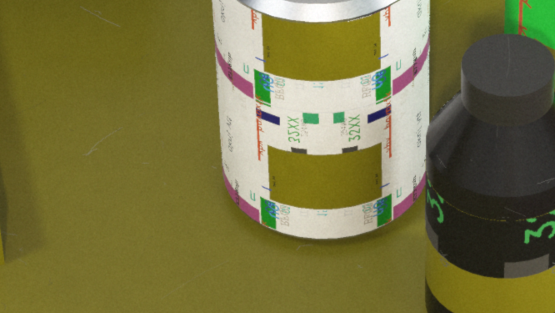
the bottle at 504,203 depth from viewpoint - 95.6 centimetres
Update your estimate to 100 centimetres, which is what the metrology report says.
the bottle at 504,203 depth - 100 centimetres
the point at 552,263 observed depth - 102.7 centimetres
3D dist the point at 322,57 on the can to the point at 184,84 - 14.2 centimetres
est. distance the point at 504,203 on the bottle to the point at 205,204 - 15.3 centimetres
